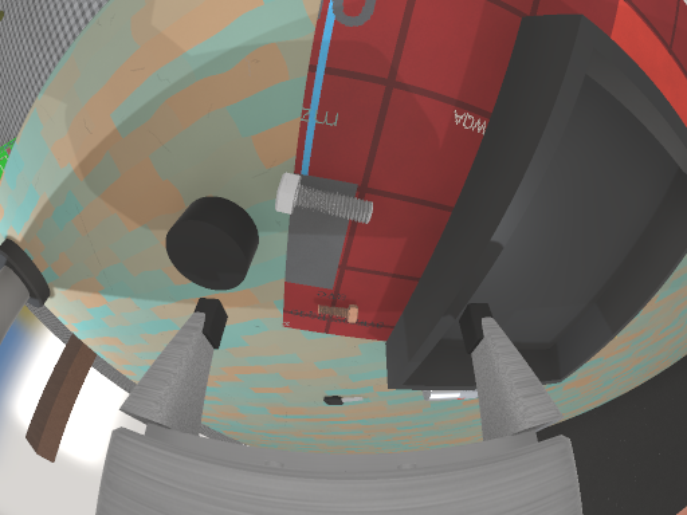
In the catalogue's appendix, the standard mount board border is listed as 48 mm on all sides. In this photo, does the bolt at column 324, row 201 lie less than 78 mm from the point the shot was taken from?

No.

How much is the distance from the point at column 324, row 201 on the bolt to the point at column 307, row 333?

They're about 111 mm apart.

